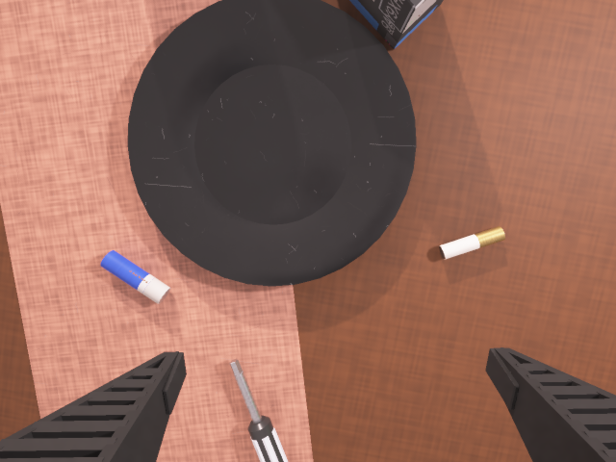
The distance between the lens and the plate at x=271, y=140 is 287mm.
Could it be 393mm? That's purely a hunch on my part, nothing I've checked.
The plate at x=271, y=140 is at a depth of 287mm.
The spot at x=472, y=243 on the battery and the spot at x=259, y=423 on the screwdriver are 201mm apart.
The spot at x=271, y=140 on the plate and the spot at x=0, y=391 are 289mm apart.
